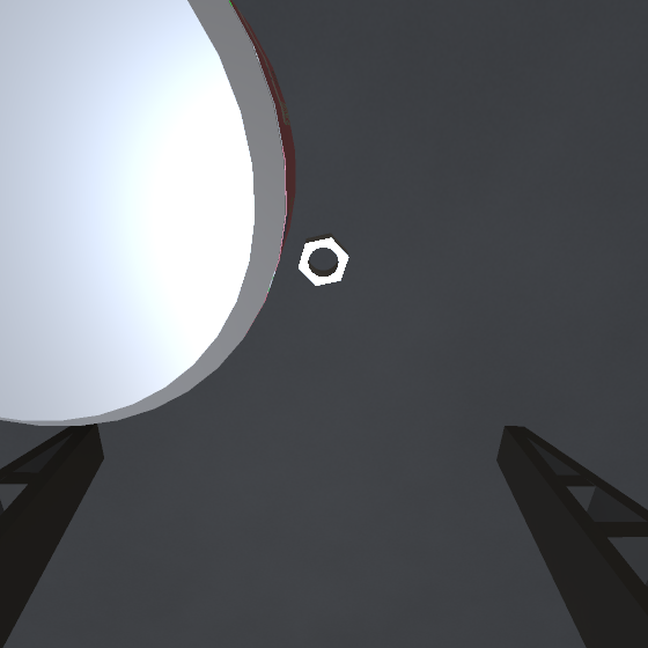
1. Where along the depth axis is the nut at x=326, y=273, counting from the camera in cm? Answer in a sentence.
The depth is 10.1 cm.
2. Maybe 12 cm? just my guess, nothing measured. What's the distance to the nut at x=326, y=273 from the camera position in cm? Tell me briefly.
About 10.1 cm from the camera.
